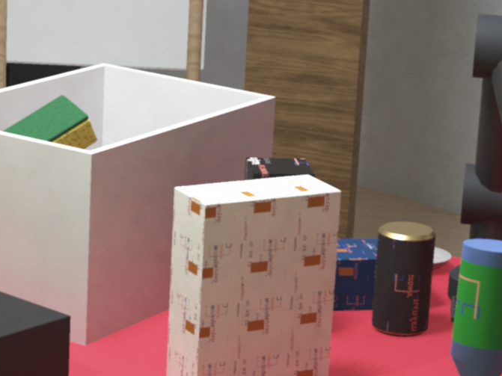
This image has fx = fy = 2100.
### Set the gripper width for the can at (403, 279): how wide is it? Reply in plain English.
I'd put it at 7 cm.

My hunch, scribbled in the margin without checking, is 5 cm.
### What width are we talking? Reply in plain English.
7 cm, roughly.

